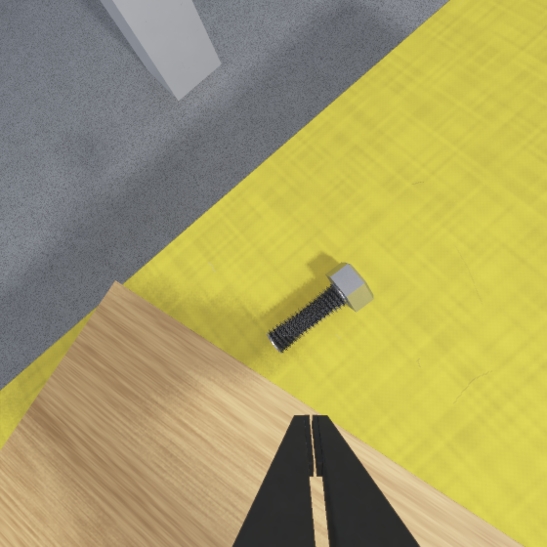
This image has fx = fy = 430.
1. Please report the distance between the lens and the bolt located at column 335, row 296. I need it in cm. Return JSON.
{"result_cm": 24}
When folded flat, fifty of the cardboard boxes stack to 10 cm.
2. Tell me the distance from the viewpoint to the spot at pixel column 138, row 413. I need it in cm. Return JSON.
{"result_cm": 26.4}
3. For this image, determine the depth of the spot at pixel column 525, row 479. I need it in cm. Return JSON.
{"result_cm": 20.7}
